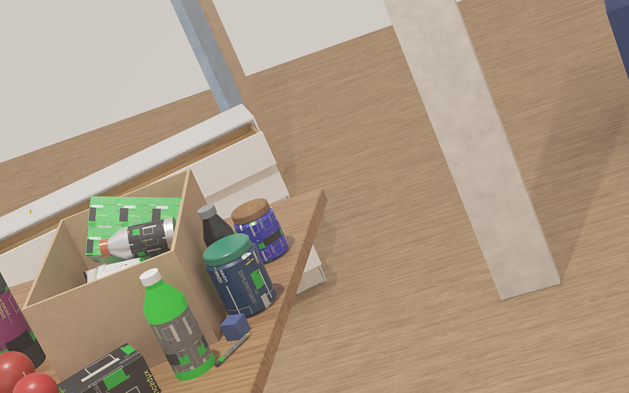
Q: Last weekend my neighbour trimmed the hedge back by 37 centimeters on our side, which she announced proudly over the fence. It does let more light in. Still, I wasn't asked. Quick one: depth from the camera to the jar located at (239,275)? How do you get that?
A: Physical size: about 8.5 cm
Opposite edges: (215, 287), (263, 264)
Size in pixels = sqrt((263 - 215)^2 + (287 - 264)^2) = 53 px
Focal length: about 1300 px
Depth = focal length * physical size / size in pixels = 1300 * 8.5 / 53 = 208.5 cm
